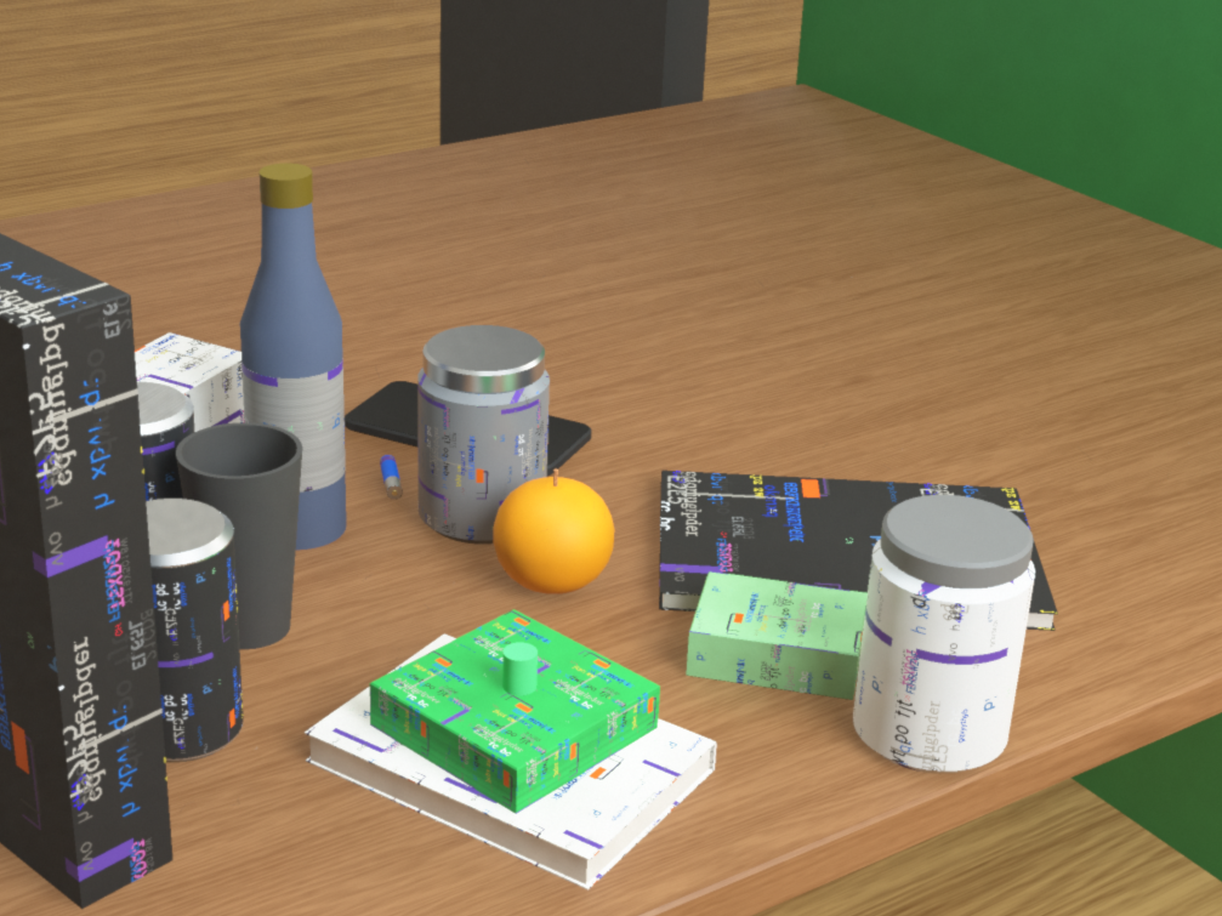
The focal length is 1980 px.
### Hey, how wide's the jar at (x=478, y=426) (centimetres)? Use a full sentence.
The width of the jar at (x=478, y=426) is 7.8 centimeters.

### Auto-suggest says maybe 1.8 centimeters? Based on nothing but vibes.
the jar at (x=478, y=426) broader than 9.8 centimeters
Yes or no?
no

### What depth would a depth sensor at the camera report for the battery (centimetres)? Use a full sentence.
The camera sees the battery at a depth of 127.4 centimeters.

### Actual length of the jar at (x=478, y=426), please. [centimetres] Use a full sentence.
The true length of the jar at (x=478, y=426), not its pixel size, is 13.4 centimeters.

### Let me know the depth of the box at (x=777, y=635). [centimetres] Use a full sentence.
Along the camera's viewing axis, the box at (x=777, y=635) is 108.1 centimeters out.

